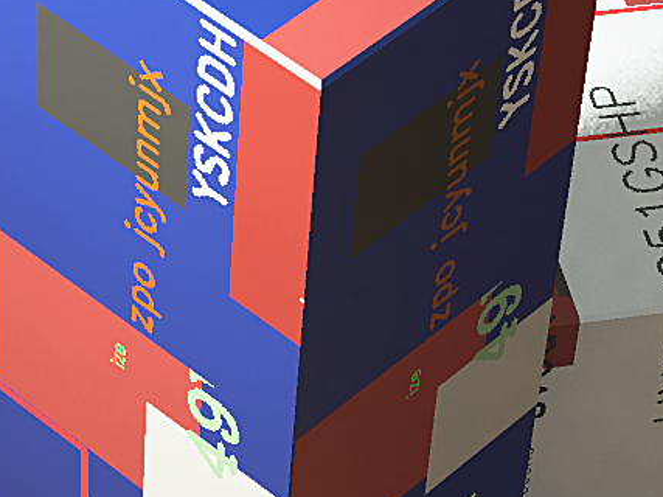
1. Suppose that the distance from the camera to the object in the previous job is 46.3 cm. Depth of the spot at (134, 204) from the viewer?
52.9 cm.
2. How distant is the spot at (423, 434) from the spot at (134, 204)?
6.6 cm.
